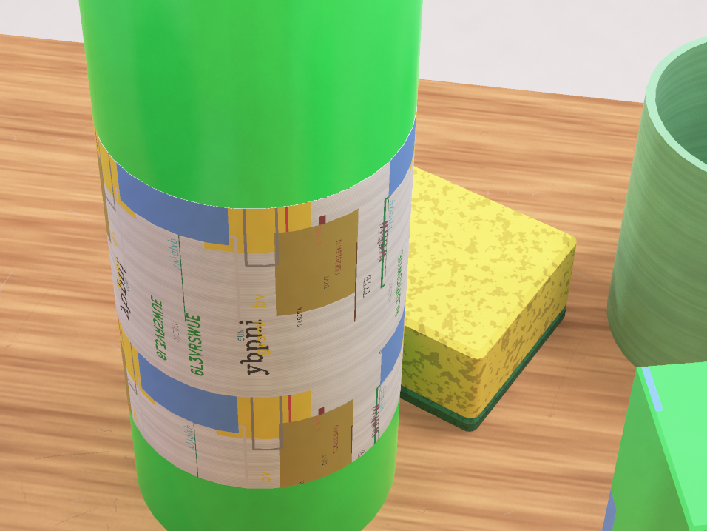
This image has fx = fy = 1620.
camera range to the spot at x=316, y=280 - 0.432 metres
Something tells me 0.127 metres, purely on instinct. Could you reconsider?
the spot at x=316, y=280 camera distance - 0.432 metres
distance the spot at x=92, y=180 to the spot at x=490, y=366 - 0.195 metres
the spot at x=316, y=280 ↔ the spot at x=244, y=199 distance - 0.037 metres
